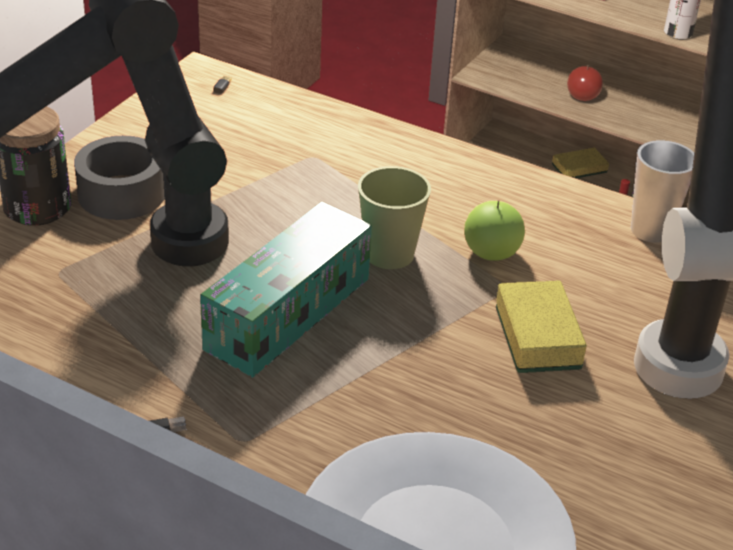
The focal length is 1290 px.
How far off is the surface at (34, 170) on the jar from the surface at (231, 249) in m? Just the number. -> 0.23
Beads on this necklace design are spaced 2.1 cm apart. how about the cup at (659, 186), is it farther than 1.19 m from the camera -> Yep.
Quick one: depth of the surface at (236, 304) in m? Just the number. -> 1.24
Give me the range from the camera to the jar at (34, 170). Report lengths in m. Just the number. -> 1.4
